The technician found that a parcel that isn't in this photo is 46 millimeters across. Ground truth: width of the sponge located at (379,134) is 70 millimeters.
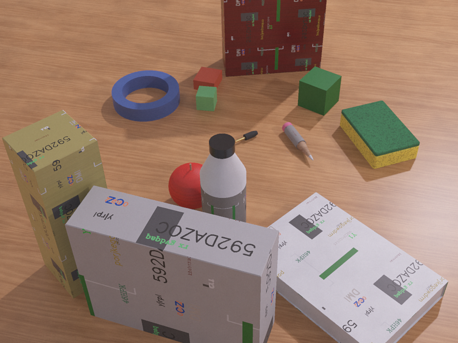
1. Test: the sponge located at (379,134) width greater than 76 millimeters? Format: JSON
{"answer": false}
